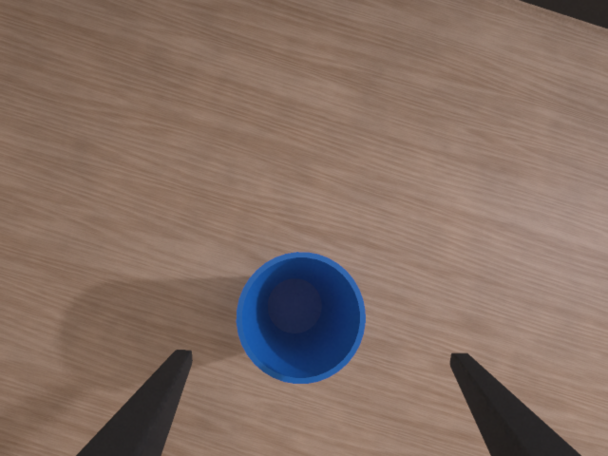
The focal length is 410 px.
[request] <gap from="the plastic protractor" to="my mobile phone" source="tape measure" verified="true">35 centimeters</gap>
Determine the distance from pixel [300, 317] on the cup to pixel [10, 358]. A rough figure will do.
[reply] My estimate is 22 centimeters.
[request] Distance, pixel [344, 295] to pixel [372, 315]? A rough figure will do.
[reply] Roughly 9 centimeters in a straight line.
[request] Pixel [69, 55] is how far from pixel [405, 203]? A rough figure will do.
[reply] Just about 30 centimeters.
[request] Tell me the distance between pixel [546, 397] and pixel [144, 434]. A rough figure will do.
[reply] Close to 32 centimeters.
